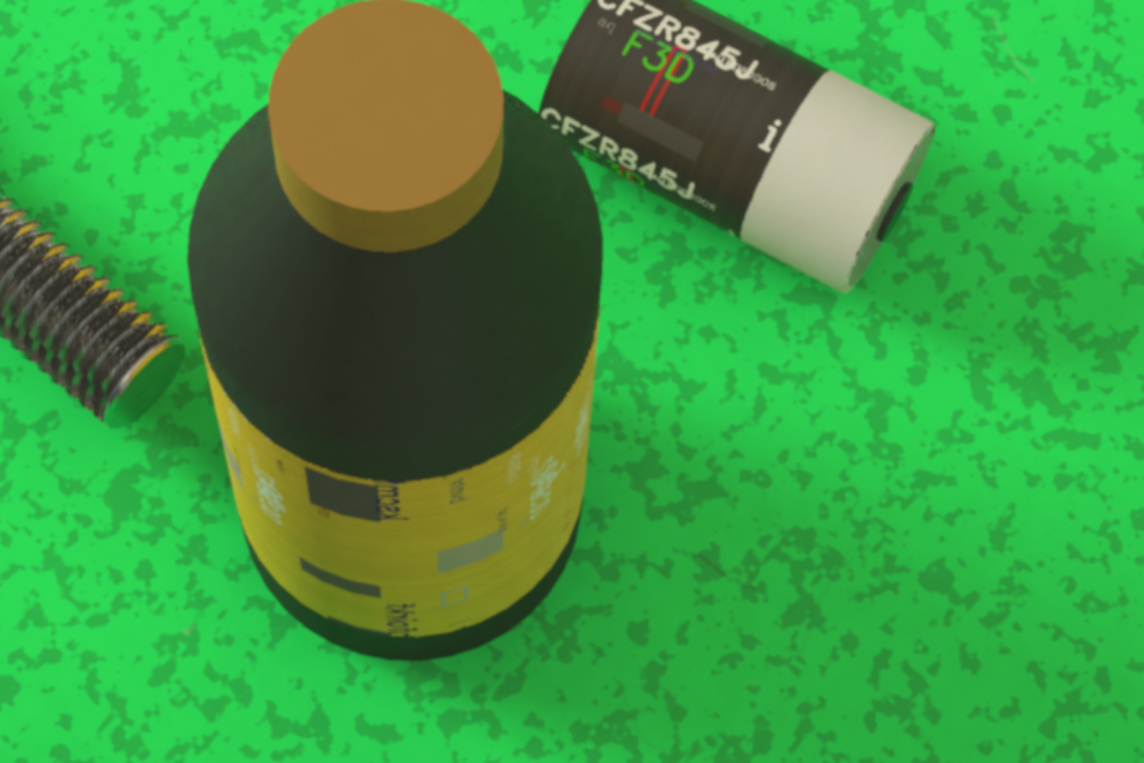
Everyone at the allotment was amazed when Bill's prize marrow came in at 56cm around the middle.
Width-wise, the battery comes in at 3cm.
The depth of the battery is 55cm.
